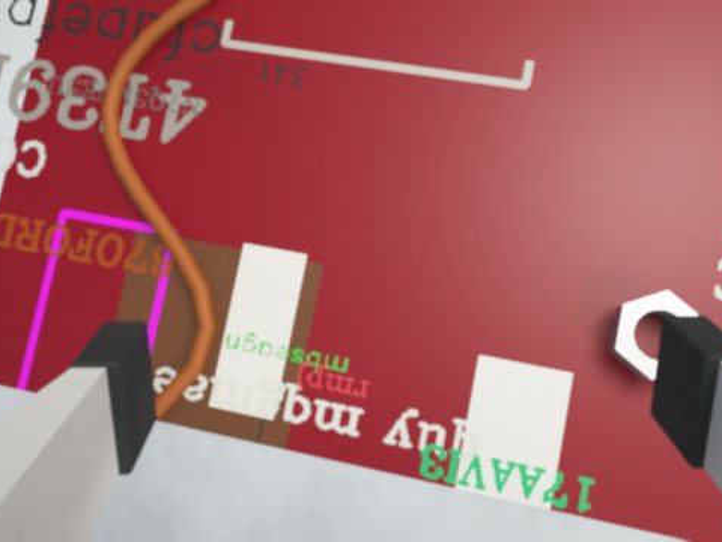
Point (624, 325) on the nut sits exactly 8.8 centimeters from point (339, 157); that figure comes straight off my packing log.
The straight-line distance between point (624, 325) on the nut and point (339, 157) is 8.8 centimeters.
